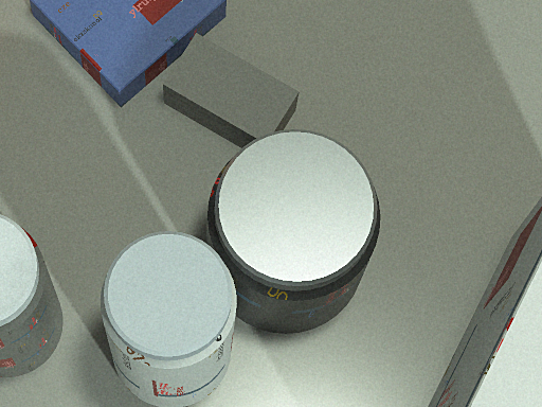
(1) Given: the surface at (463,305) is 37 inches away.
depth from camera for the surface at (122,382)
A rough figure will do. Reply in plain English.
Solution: The depth of the surface at (122,382) is 36 inches.
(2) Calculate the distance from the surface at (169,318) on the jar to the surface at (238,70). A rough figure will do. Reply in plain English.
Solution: Measured point to point, the surface at (169,318) on the jar and the surface at (238,70) are 8 inches apart.
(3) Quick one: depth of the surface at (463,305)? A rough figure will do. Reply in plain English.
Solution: The surface at (463,305) sits 37 inches from the camera.
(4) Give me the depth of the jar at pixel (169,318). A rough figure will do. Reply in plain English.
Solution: Measured from the camera, the jar at pixel (169,318) is 31 inches away.
